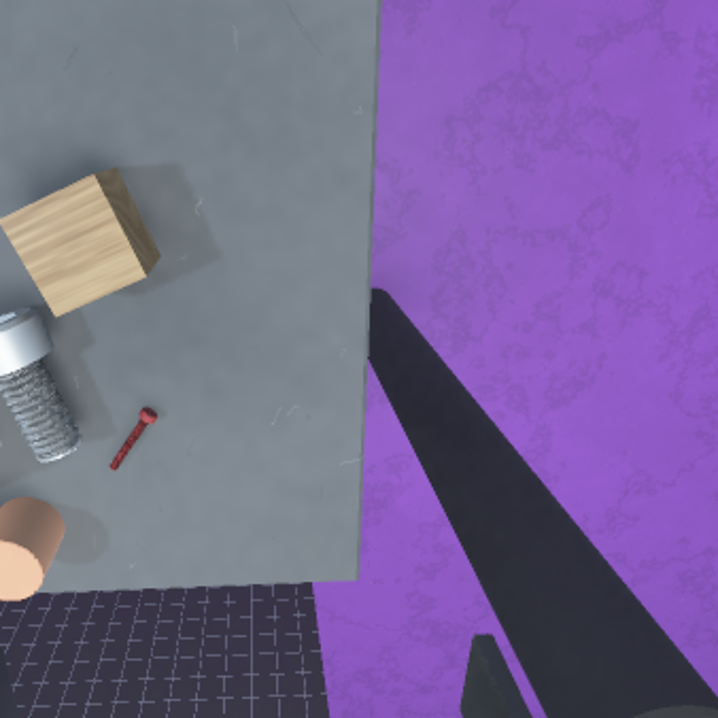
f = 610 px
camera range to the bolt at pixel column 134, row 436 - 9.5in
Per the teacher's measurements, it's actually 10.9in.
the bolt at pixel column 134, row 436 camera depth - 10.9in
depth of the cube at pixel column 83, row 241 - 8.4in
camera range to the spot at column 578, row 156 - 51.8in
